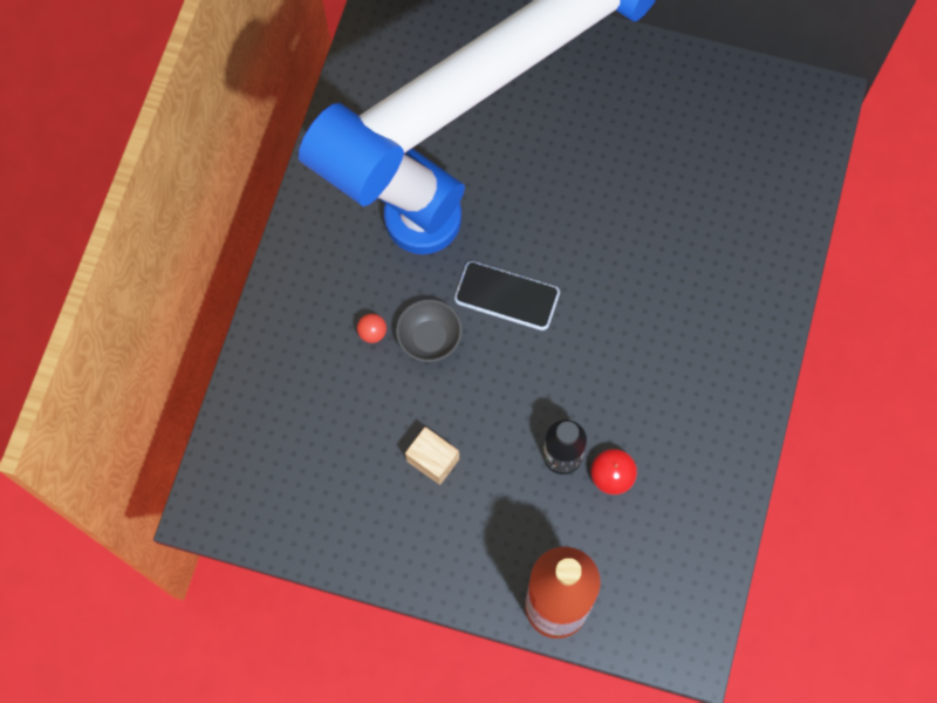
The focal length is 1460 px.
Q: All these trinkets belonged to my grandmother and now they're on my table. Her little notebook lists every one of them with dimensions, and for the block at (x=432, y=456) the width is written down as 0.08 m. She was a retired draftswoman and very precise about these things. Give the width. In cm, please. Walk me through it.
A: Real size = 8.0 cm (given)
Answer: 8.0 cm
